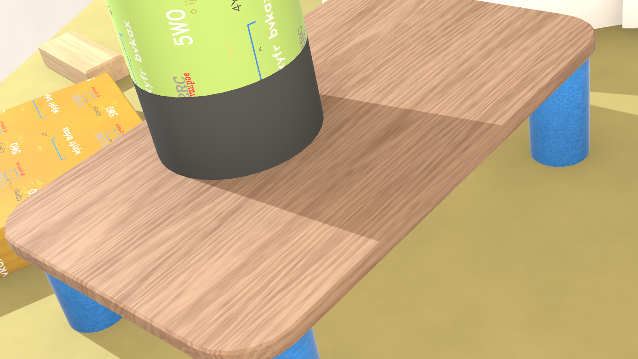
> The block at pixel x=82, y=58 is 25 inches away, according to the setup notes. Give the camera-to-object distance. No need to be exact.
25 inches
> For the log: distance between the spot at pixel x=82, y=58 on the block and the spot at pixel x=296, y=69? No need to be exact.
12 inches
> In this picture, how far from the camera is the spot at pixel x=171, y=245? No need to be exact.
14 inches
